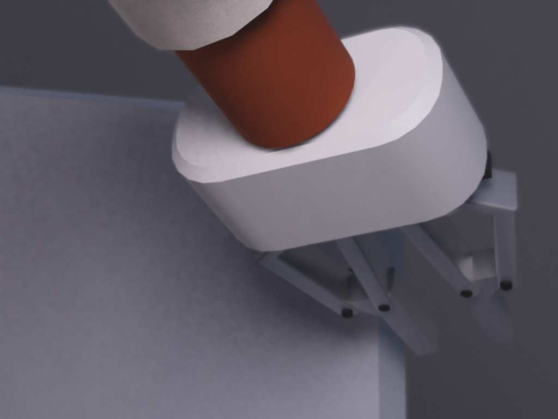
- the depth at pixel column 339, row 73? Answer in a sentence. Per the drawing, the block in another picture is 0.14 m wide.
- Its depth is about 0.396 m.
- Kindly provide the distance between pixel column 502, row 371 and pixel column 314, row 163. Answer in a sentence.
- That's roughly 2.414 m.
